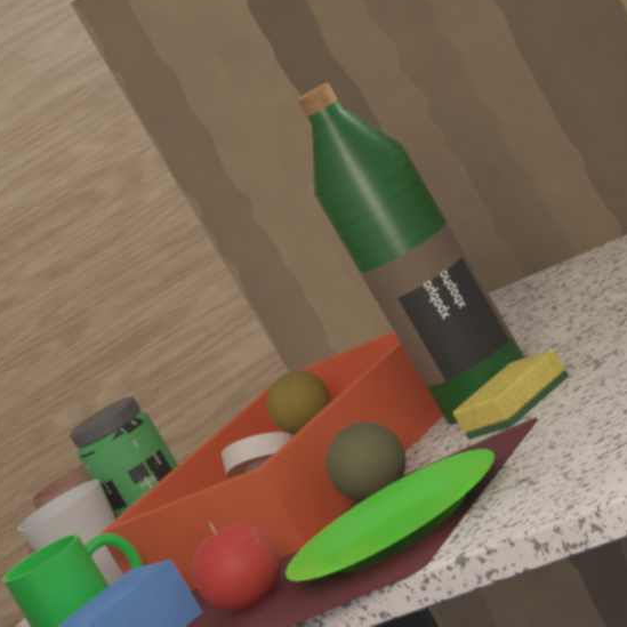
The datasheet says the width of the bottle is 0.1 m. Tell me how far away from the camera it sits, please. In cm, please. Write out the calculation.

Actual span = 10.0 cm (your figure)
Edges: (358, 271), (445, 221)
Span in pixels = √((445 − 358)² + (271 − 221)²) = 100 px
Focal length ≈ 3130 px
Depth = focal length × actual span / span in pixels = 3130 × 10.0 / 100 = 313.0 cm
